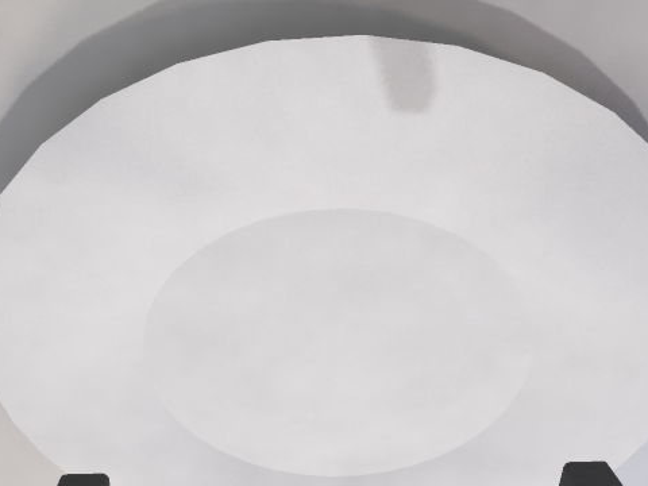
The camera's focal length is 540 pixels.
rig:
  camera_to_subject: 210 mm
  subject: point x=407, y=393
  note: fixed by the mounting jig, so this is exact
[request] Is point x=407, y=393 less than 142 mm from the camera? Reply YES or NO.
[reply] NO
